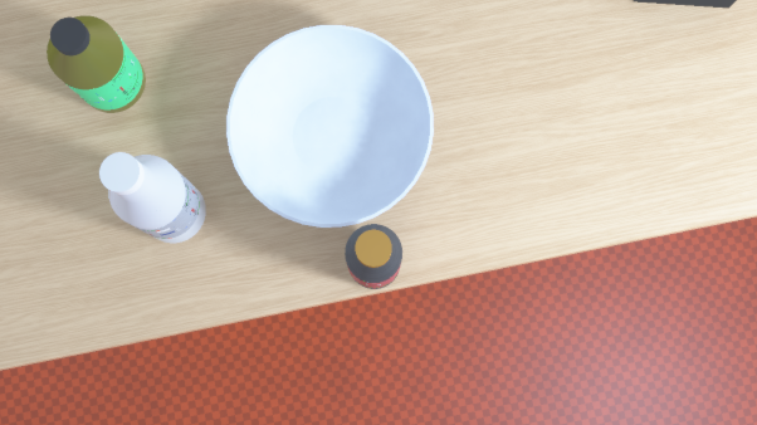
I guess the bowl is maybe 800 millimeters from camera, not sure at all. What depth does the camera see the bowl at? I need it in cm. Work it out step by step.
Real span ≈ 19.0 cm
Edges: (226, 126), (433, 126)
Apparent span = 433 − 226 = 207 px
Focal length ≈ 1130 px
Depth = focal length × real span ÷ apparent span = 1130 × 19.0 ÷ 207 = 103.7 cm
